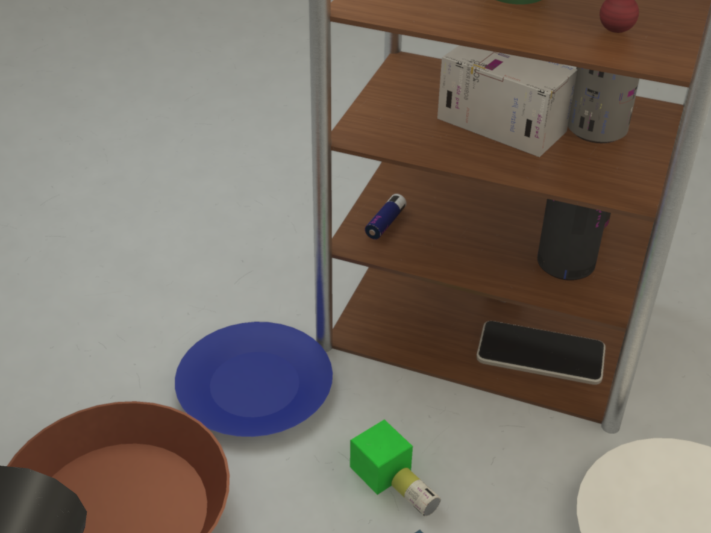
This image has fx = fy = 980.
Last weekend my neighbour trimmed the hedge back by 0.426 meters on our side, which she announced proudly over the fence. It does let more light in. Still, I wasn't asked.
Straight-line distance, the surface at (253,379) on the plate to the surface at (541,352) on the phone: 0.355 meters.
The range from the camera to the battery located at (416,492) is 1.035 meters.
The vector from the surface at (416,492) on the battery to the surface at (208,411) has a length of 0.264 meters.
